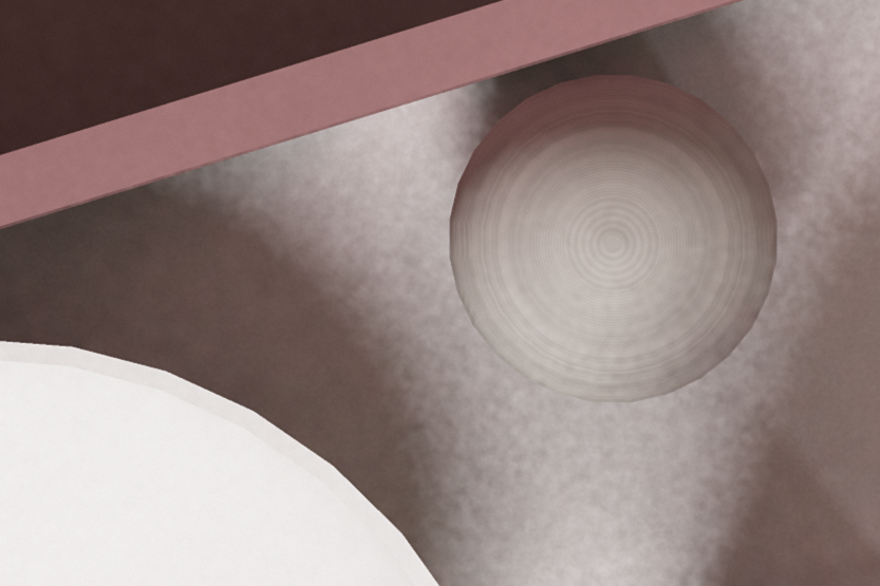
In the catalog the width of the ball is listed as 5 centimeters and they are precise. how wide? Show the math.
Actual span = 5.0 cm (your figure)
No estimate is needed, so the answer is 5.0 cm.
